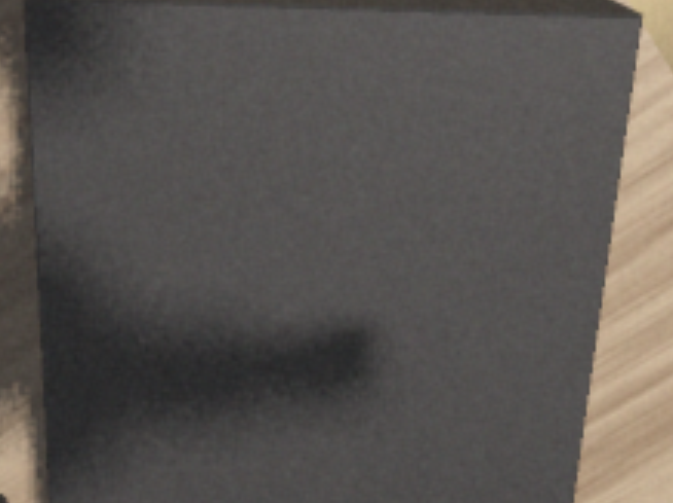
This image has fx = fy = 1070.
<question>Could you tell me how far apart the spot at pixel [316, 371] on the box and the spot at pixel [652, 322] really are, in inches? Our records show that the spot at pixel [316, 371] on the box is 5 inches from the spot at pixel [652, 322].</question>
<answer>5 inches.</answer>
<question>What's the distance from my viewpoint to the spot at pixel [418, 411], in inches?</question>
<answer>Roughly 10 inches.</answer>
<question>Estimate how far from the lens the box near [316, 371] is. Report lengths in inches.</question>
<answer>Roughly 10 inches.</answer>
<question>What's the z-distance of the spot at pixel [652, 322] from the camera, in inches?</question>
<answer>Roughly 13 inches.</answer>
